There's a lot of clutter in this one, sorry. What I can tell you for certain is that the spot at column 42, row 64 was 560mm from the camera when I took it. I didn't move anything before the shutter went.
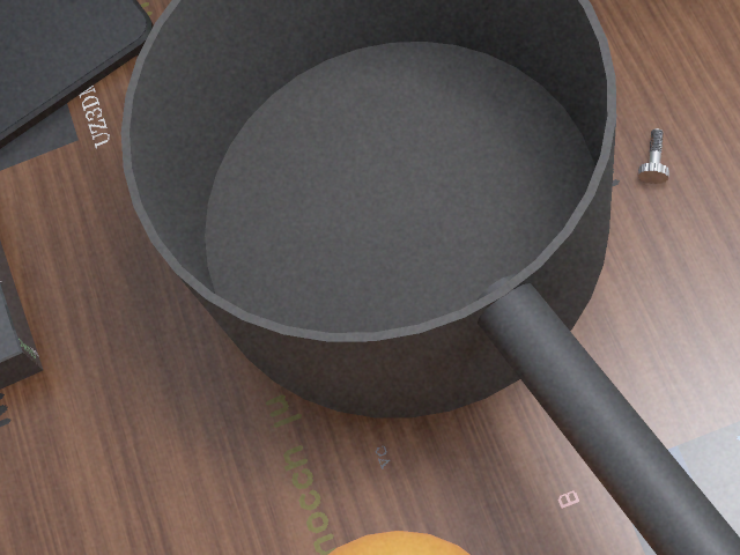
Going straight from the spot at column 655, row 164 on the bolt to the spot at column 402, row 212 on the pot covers 90mm.
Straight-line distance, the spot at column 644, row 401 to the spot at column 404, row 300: 90mm.
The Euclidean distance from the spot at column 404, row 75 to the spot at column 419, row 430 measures 136mm.
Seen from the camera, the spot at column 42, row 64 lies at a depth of 560mm.
